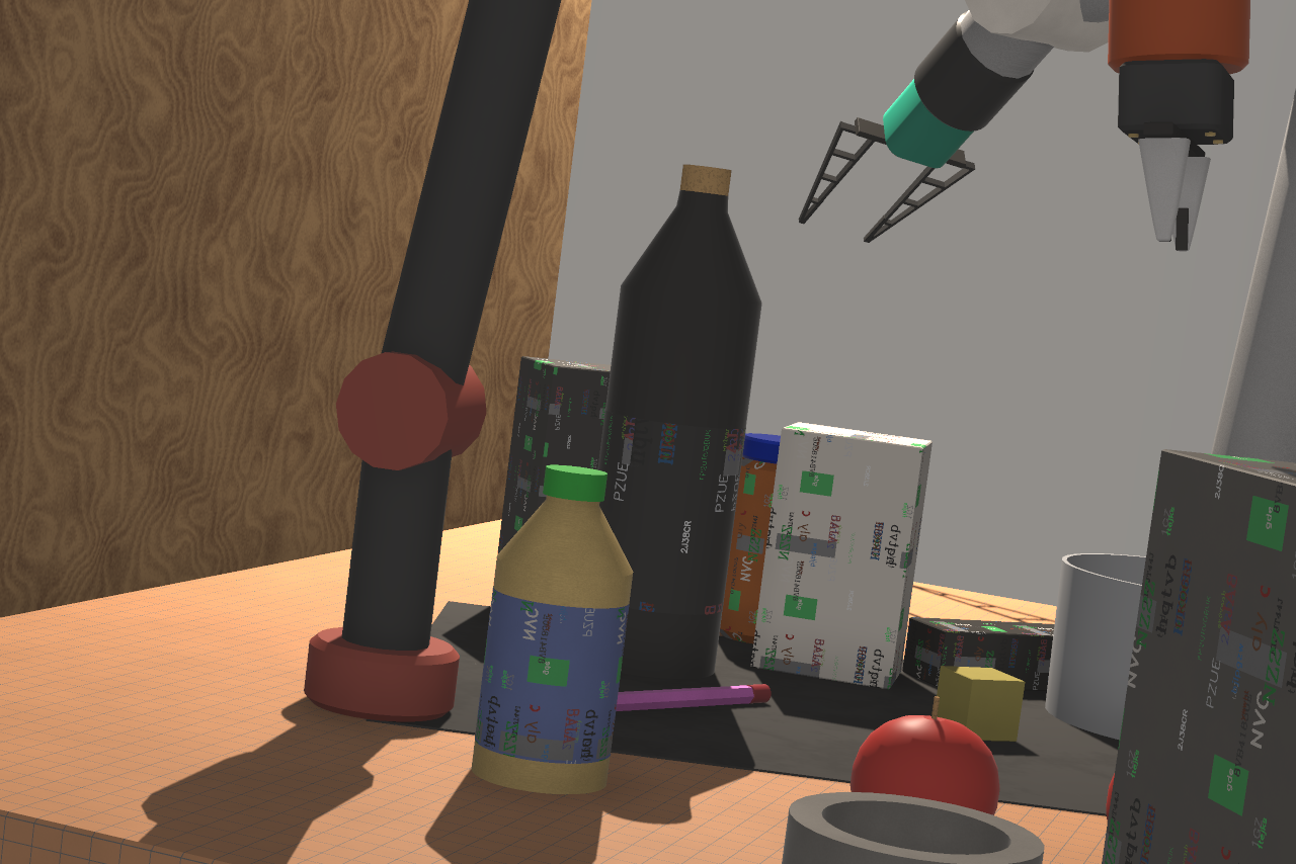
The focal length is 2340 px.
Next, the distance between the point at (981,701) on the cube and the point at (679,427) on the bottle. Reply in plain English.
The Euclidean distance from the point at (981,701) on the cube to the point at (679,427) on the bottle measures 0.24 metres.

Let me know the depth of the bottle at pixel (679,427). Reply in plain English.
Seen from the camera, the bottle at pixel (679,427) lies at a depth of 1.41 metres.

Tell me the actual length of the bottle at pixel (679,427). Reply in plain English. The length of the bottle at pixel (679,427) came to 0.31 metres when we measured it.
The true length of the bottle at pixel (679,427), not its pixel size, is 0.31 metres.

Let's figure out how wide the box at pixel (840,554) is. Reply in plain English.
The width across the box at pixel (840,554) works out to 0.09 metres.

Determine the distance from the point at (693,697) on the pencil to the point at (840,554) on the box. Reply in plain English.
Straight-line distance, the point at (693,697) on the pencil to the point at (840,554) on the box: 0.18 metres.

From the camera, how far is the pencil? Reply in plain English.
The z-distance from the camera to the pencil is 1.33 metres.

